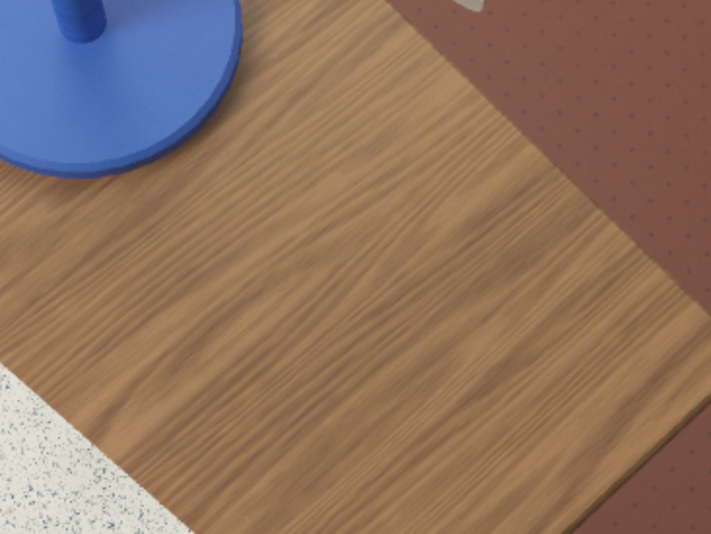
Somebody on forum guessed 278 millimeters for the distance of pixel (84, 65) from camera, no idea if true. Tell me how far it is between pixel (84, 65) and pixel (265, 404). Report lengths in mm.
They're about 176 millimeters apart.

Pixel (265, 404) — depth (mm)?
About 784 millimeters.

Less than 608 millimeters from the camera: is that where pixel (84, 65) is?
No

